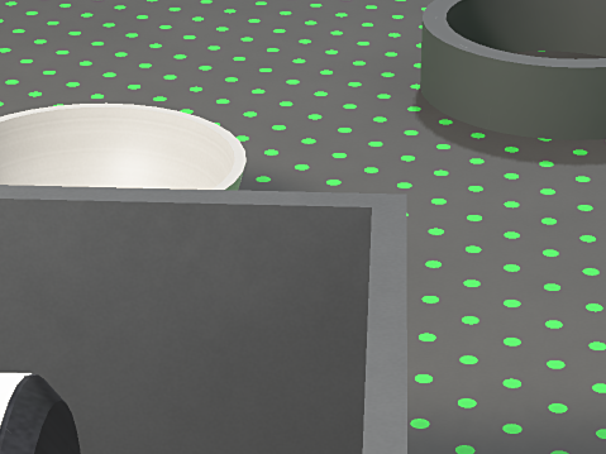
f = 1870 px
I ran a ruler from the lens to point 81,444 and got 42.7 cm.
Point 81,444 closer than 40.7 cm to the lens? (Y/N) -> N.
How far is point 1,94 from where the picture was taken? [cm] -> 69.8 cm.
